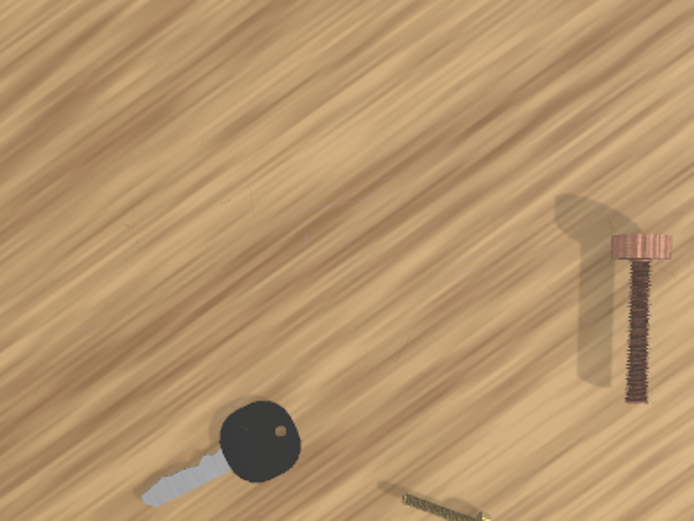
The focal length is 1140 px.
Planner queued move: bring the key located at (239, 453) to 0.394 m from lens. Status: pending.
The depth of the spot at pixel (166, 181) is 0.391 m.
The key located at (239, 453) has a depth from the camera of 0.388 m.
